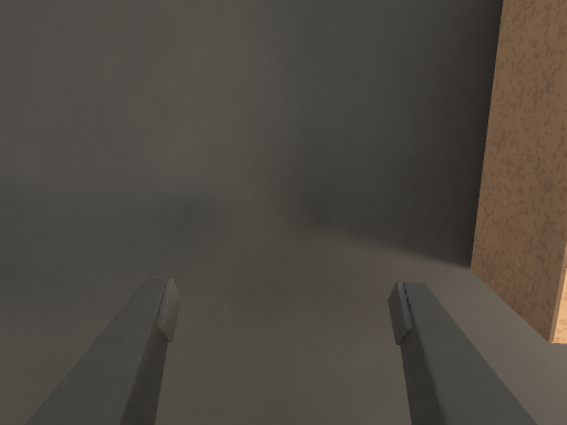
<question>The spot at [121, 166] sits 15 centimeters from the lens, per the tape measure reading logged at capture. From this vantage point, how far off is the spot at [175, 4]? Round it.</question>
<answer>About 13 centimeters</answer>
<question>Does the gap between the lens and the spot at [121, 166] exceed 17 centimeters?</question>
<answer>No</answer>
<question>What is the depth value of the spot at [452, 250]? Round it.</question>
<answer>About 14 centimeters</answer>
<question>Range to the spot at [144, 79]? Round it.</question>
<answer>About 14 centimeters</answer>
